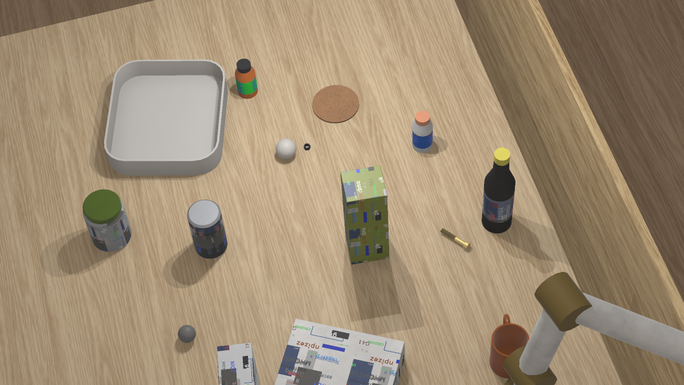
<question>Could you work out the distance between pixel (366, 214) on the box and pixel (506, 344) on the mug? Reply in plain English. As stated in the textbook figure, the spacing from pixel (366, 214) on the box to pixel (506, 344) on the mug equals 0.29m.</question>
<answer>0.29m</answer>
